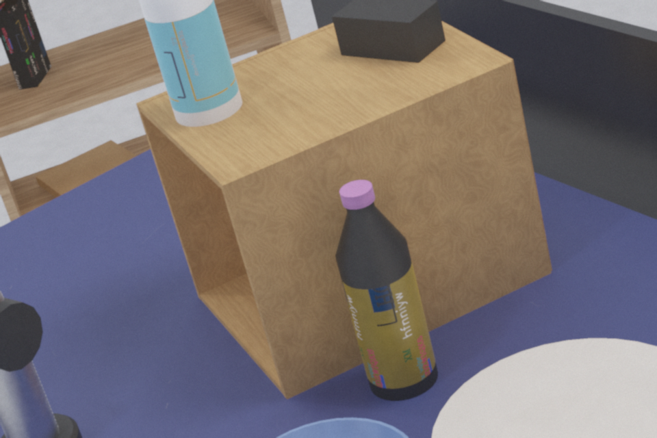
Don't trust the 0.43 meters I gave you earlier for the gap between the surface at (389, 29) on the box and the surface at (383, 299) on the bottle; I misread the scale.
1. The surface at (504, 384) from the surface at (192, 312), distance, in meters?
Around 0.41 meters.
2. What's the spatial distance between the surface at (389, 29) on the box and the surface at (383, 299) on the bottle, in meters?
Around 0.28 meters.
